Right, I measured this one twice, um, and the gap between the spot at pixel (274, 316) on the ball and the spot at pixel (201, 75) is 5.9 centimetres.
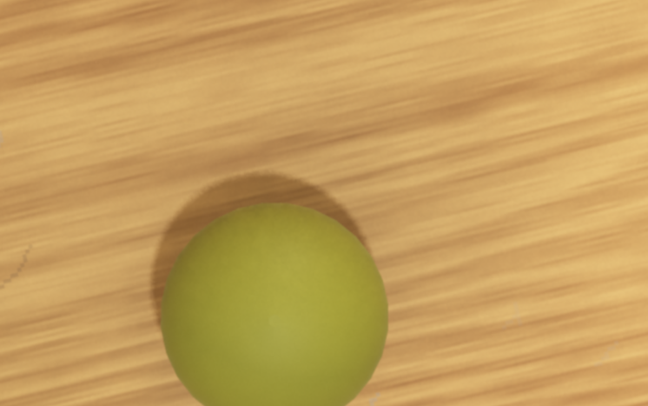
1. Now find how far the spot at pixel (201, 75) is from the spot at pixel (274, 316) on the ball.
5.9 centimetres
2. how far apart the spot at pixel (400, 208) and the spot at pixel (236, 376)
5.4 centimetres
